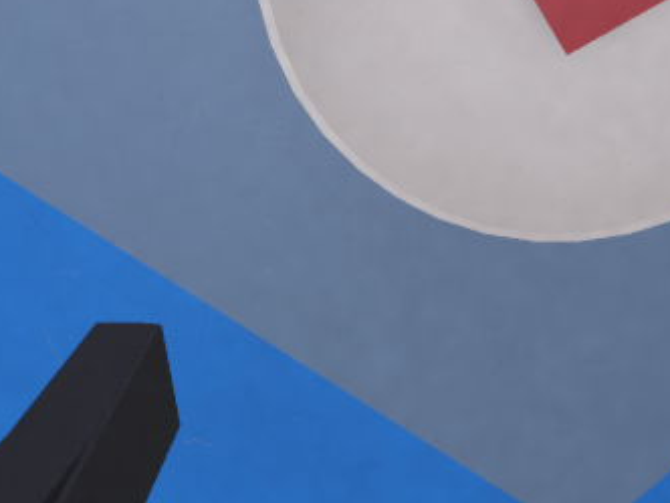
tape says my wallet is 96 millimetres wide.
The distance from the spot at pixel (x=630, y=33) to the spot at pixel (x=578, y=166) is 49 millimetres.
